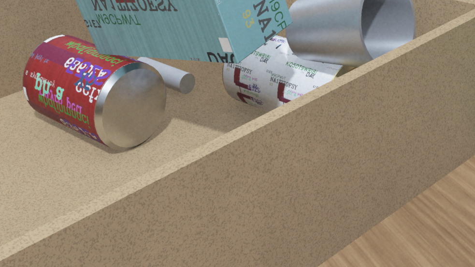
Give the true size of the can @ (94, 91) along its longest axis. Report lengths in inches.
Around 5 inches.

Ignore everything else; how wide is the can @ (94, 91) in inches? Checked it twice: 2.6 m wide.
Roughly 2.6 inches. The 2.6 m figure must have the wrong number or unit.

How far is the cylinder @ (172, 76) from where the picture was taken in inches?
Around 31.2 inches.

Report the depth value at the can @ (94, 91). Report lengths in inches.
Around 26.1 inches.

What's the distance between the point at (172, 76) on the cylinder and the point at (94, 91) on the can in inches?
Around 5.5 inches.

